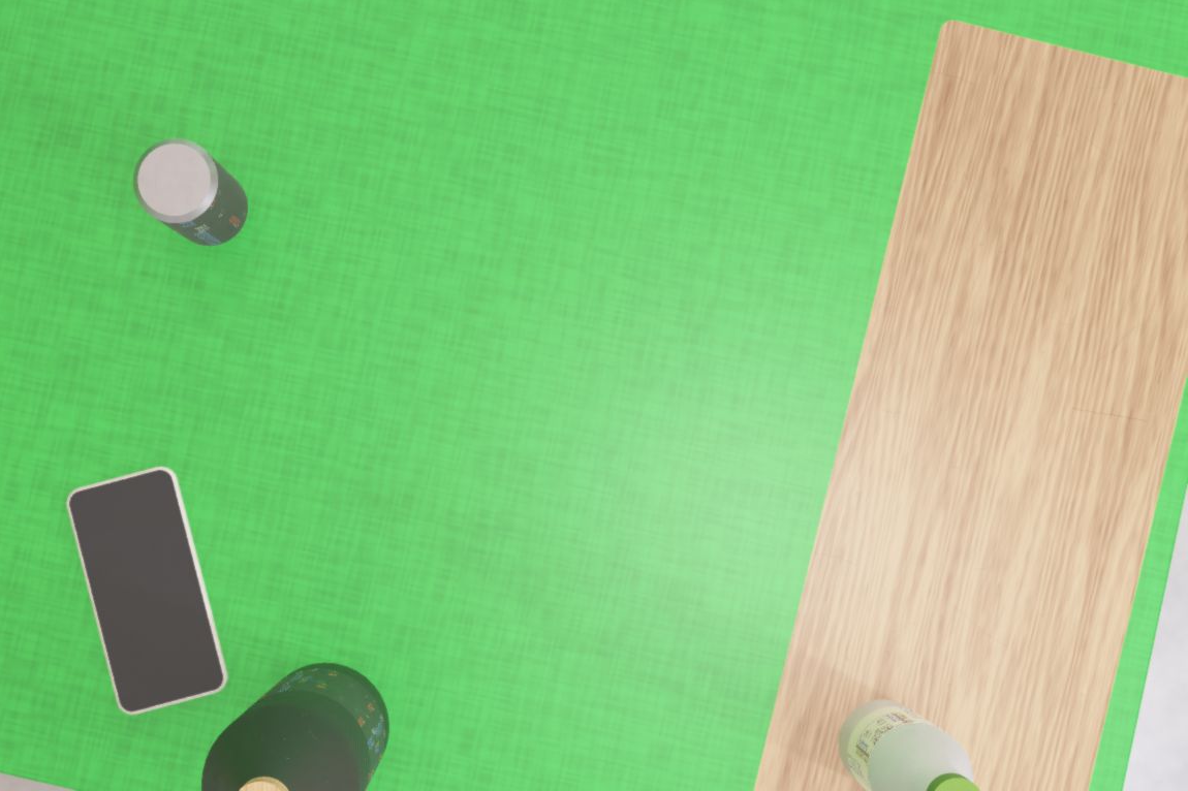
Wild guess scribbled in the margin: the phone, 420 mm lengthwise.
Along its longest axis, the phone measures 158 mm.
